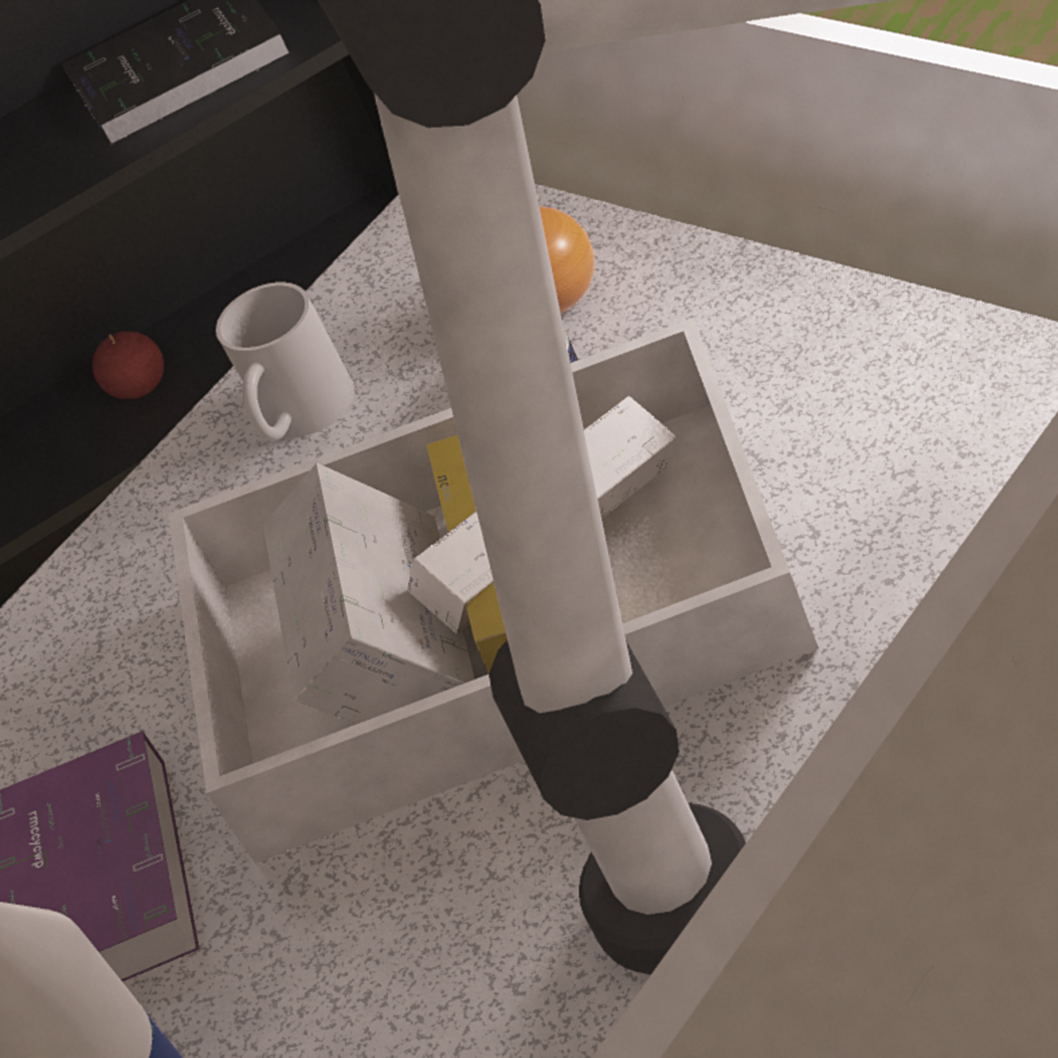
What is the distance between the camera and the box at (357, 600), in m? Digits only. 1.62
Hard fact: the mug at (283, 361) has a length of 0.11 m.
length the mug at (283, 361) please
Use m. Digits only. 0.11
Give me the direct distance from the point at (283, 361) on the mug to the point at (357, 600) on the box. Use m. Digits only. 0.29
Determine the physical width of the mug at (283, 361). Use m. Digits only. 0.07
